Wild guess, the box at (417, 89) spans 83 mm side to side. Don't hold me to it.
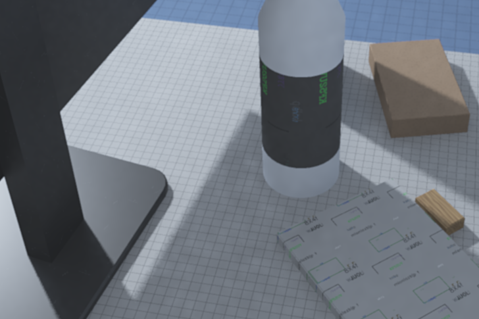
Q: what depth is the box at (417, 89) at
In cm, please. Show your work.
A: Real span ~ 8.8 cm
Edge pixels: (380, 99), (455, 77)
Span in pixels = sqrt((455 - 380)**2 + (99 - 77)**2) = 78 px
Focal length ~ 860 px
Distance from the camera = focal length * real span / span in pixels = 860 * 8.8 / 78 = 97.0 cm
